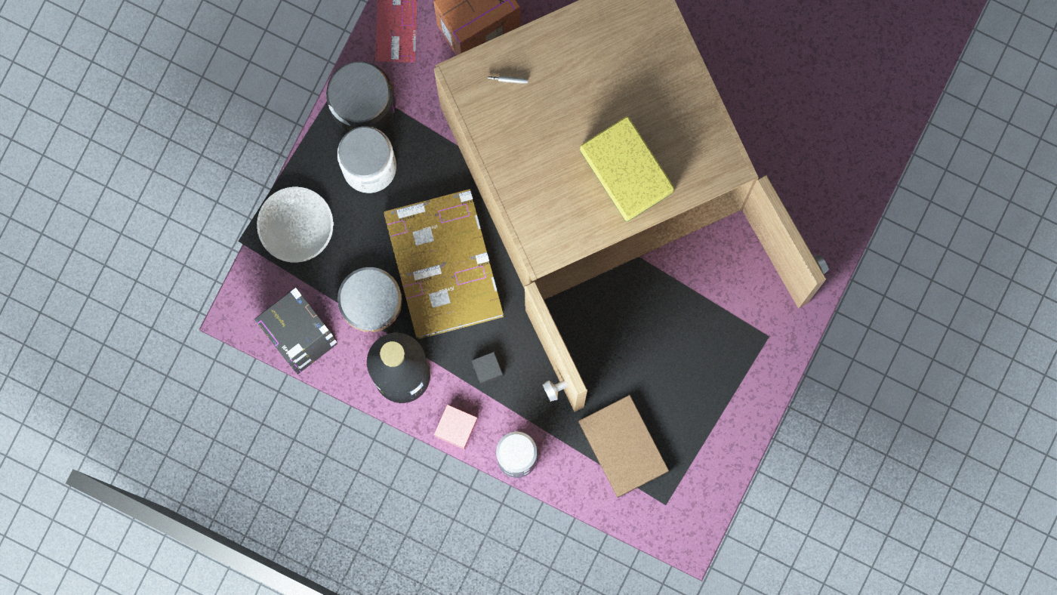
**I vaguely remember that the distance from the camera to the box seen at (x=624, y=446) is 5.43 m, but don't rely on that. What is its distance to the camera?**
roughly 4.21 m

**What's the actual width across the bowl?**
roughly 0.1 m

